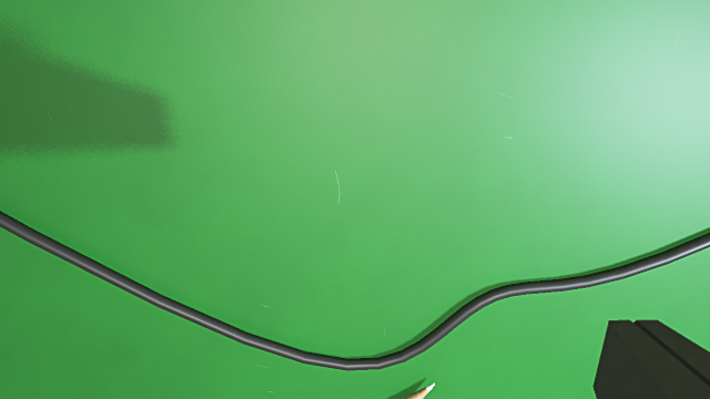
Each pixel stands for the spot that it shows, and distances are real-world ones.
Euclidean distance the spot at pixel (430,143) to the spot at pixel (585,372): 0.142 meters
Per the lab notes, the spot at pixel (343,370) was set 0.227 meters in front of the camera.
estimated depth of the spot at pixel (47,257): 0.202 meters
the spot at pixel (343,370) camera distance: 0.227 meters
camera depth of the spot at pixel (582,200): 0.192 meters
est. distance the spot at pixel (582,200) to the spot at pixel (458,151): 0.057 meters
